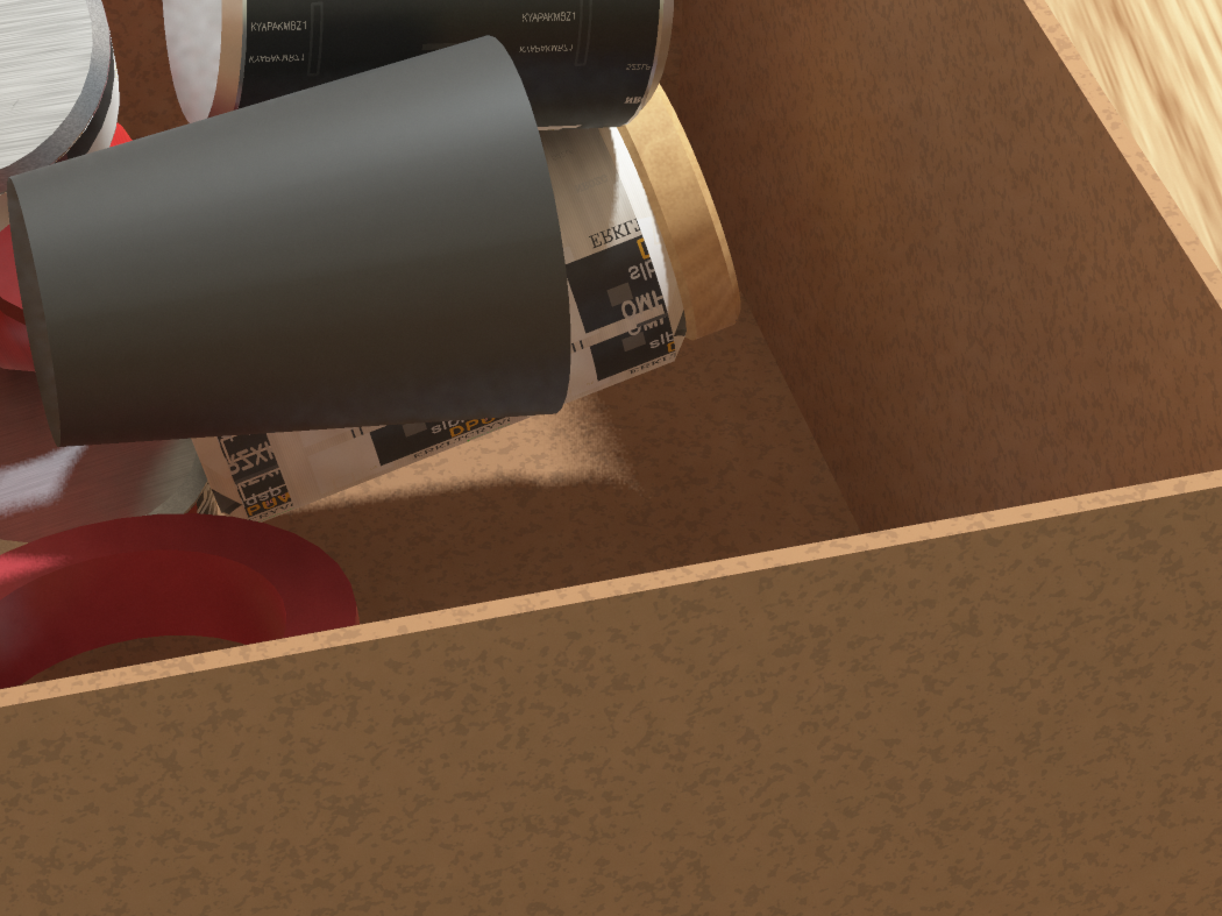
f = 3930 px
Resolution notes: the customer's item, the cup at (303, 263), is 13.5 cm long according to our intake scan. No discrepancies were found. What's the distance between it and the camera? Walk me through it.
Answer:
Physical size = 13.5 cm (given)
Opposite edges: (23, 315), (557, 218)
Apparent size = sqrt((557 - 23)^2 + (315 - 218)^2) = 543 px
Distance = focal length * physical size / apparent size = 3930 * 13.5 / 543 = 97.7 cm
